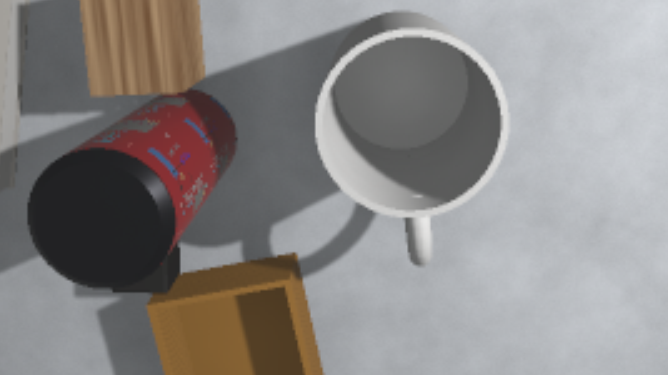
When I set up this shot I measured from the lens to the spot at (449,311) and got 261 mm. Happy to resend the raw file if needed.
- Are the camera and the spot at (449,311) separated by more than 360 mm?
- No.
